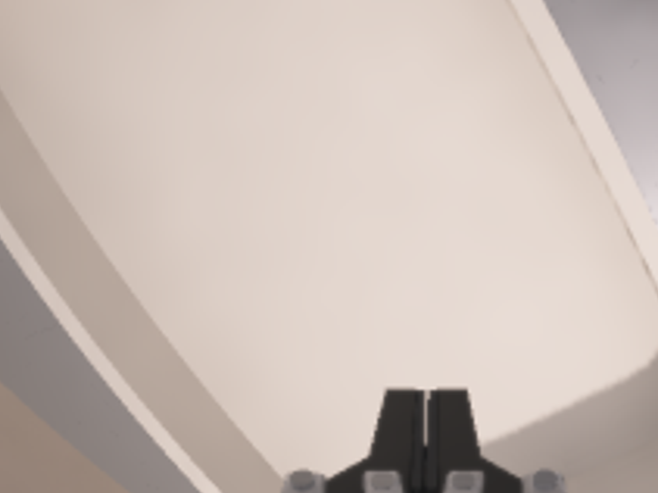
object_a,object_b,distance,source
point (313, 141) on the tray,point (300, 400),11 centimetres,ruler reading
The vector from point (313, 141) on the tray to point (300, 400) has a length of 11 centimetres.
